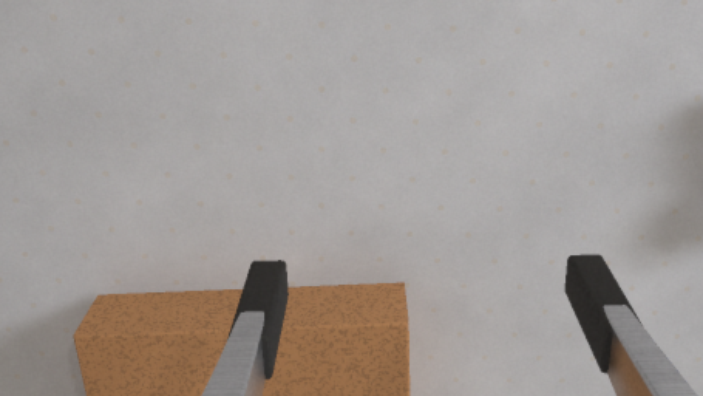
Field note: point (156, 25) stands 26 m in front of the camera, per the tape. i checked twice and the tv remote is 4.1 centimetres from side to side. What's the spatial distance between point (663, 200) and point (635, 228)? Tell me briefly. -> Straight line: 1.5 centimetres.
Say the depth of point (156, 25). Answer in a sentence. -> I think there's been a mix-up: it looks like 26.5 centimetres, not 26 m.
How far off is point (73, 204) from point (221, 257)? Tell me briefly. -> Roughly 5.9 centimetres in a straight line.
